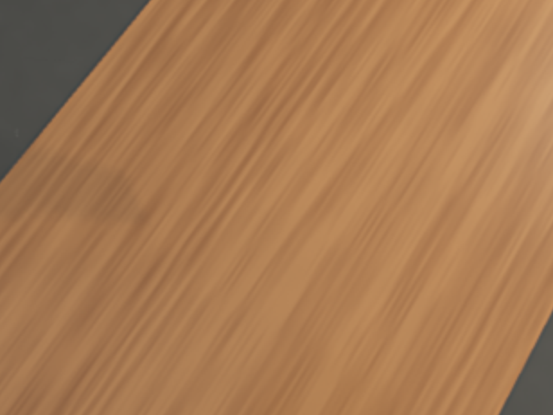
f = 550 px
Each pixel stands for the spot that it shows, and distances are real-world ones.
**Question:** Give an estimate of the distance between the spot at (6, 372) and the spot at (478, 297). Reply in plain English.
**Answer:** It comes to 194 mm.

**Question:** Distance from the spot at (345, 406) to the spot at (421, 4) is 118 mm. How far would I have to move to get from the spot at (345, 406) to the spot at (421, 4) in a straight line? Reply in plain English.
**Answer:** The stated value is 118 mm.

